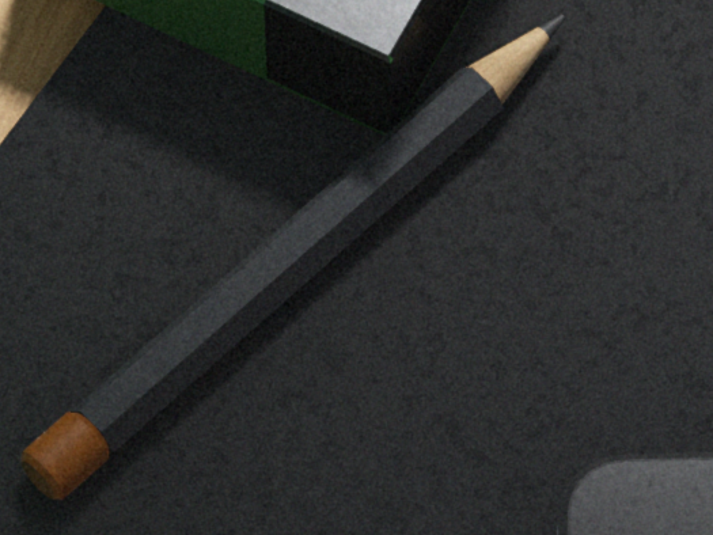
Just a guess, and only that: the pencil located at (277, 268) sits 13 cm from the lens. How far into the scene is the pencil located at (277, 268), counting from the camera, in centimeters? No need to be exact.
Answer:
110
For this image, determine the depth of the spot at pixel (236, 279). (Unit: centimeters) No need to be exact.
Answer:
110
